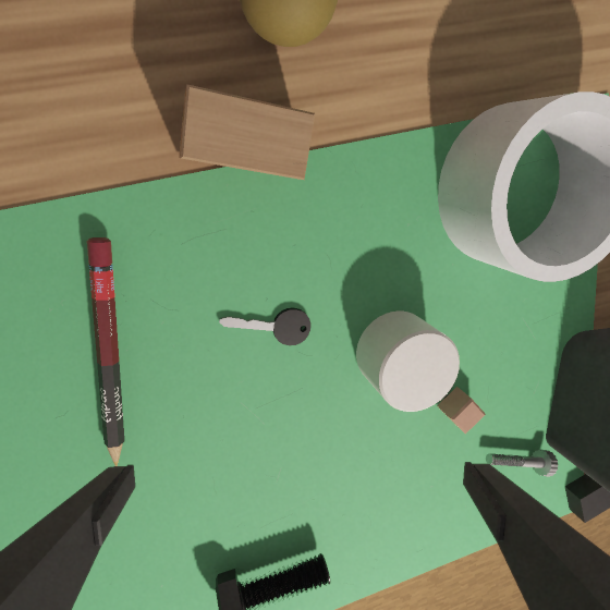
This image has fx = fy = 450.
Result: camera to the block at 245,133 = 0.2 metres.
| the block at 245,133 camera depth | 0.2 metres |
